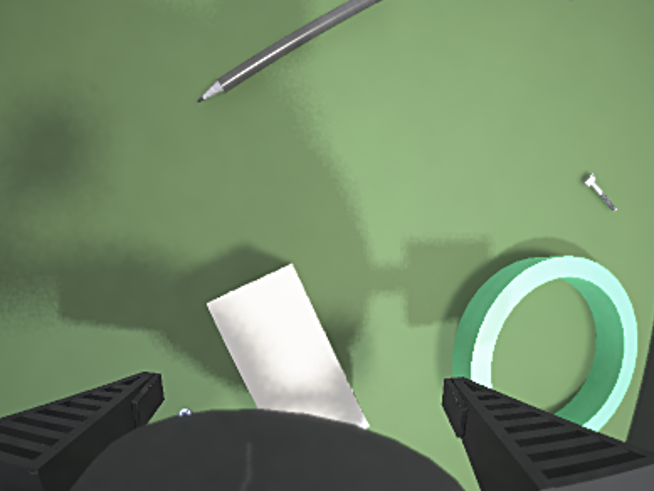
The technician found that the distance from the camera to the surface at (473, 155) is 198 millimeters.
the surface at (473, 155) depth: 198 millimeters
